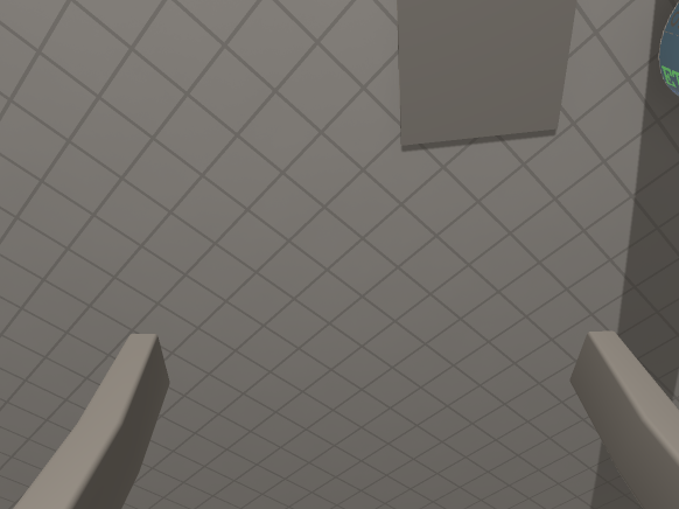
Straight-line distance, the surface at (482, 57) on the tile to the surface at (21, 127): 30 centimetres.
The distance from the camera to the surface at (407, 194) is 36 centimetres.
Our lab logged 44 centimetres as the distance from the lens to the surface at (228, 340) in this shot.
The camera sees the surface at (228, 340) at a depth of 44 centimetres.
